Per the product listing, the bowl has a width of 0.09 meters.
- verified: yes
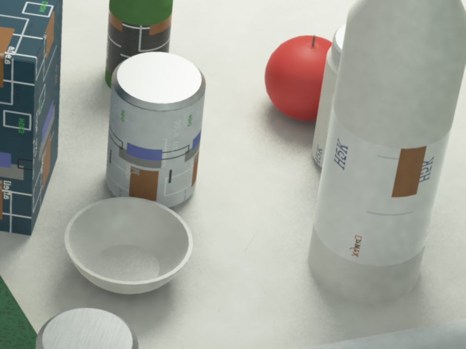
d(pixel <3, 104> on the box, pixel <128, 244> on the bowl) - 0.15 meters
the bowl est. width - 0.09 meters
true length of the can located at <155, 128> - 0.11 meters
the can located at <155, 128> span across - 0.07 meters
